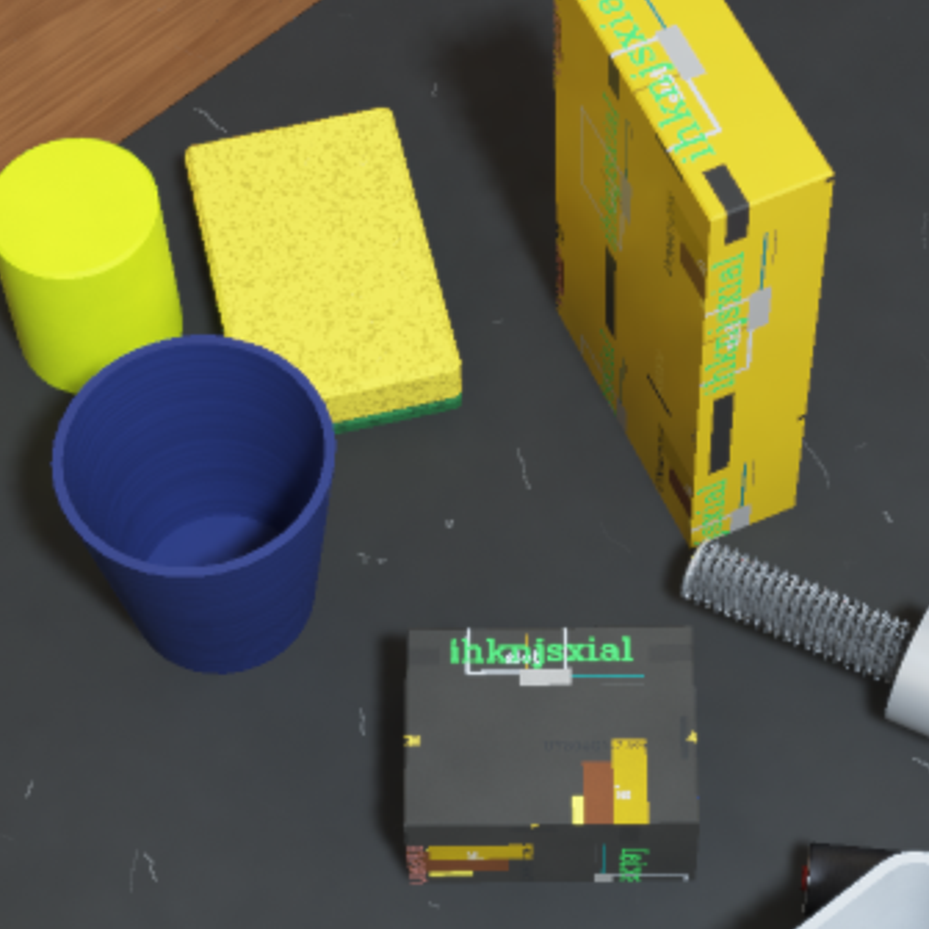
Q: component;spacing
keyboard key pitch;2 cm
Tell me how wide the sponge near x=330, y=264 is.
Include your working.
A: Distance from the camera ≈ 94.1 cm
Edges: (216, 301), (429, 253)
Span in pixels = √((429 - 216)² + (301 - 253)²) = 218 px
Focal length ≈ 3000 px
Real span = distance from the camera × span in pixels / focal length = 94.1 × 218 / 3000 = 6.8 cm
